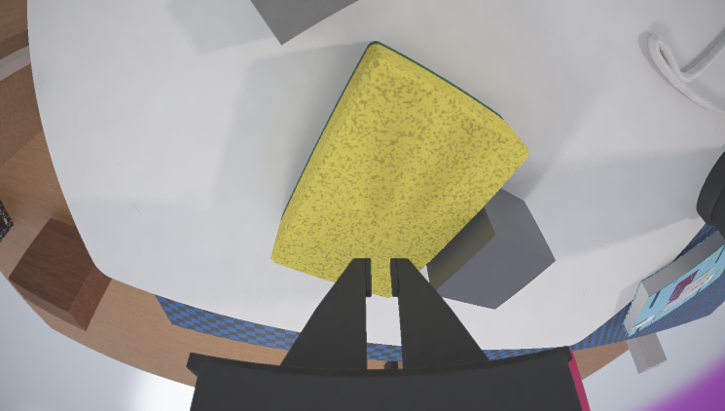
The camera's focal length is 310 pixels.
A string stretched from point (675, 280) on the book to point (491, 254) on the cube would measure 310 mm.
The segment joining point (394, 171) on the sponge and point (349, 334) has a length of 59 mm.
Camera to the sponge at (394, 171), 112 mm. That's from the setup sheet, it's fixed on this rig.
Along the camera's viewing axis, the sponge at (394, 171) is 112 mm out.
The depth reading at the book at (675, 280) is 209 mm.
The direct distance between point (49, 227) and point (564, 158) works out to 2347 mm.
